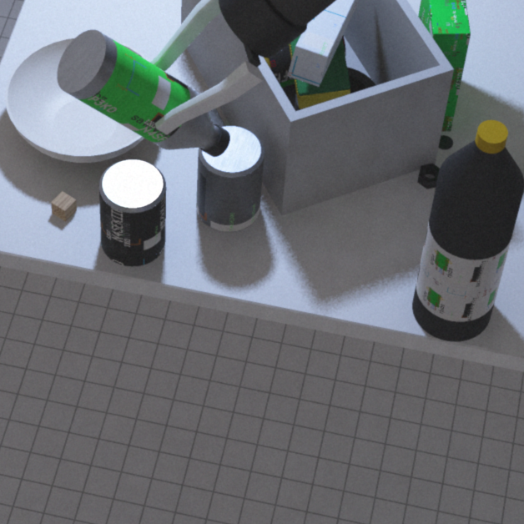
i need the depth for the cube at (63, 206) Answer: 2.16 m.
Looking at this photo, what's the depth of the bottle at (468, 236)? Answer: 1.92 m.
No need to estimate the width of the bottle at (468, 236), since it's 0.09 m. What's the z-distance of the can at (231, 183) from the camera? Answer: 2.2 m.
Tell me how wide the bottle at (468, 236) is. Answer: 0.09 m.
